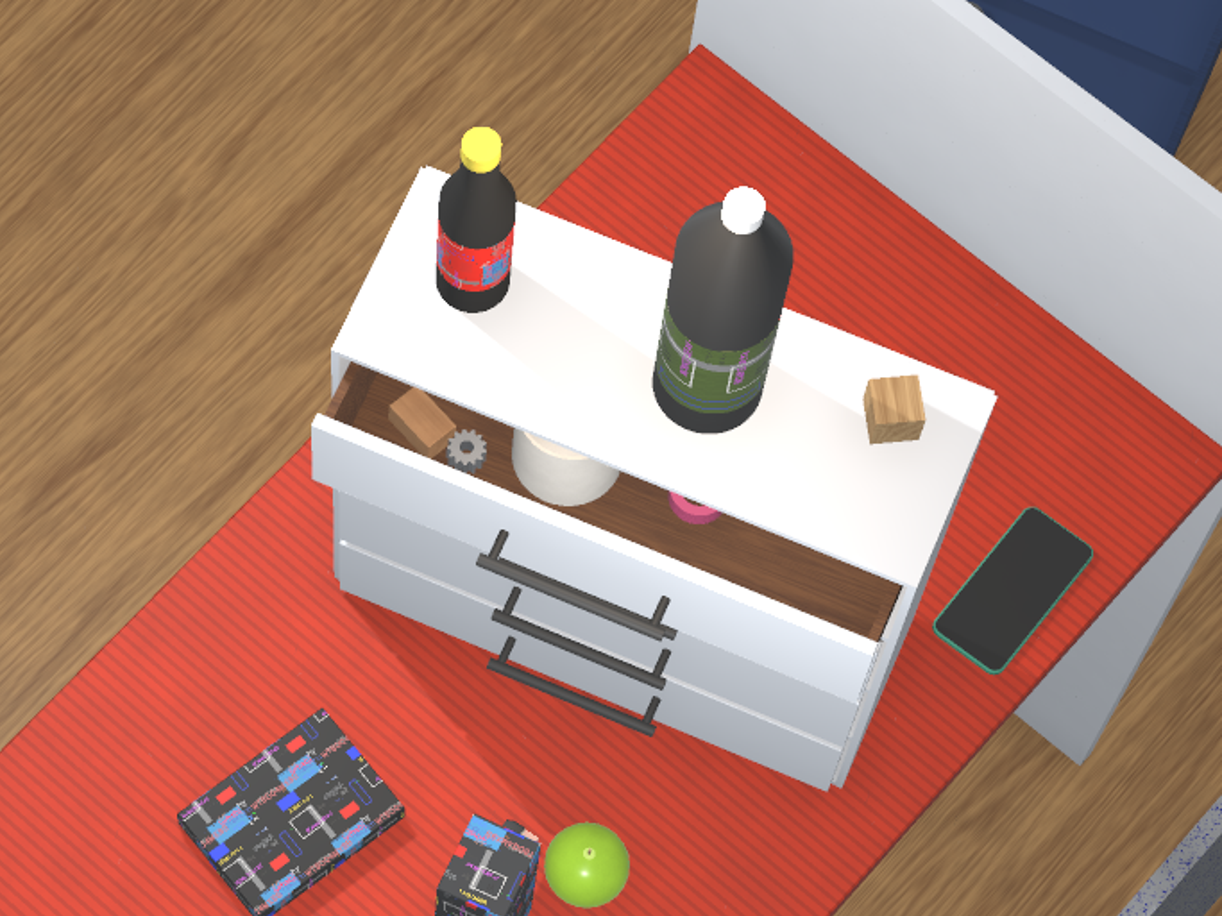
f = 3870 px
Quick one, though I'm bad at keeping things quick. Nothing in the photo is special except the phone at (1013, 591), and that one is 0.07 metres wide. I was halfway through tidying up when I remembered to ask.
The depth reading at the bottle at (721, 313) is 2.68 metres.
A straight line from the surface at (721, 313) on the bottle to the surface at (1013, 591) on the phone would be 0.74 metres long.
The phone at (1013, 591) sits 3.31 metres from the camera.
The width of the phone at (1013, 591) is 0.07 metres.
